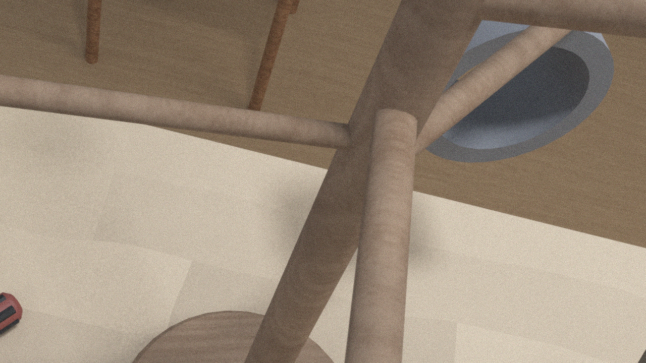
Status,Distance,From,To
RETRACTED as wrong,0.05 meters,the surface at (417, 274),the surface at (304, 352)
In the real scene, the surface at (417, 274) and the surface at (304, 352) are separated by 0.114 meters, point to point.
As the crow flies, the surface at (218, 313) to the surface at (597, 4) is 0.36 meters.
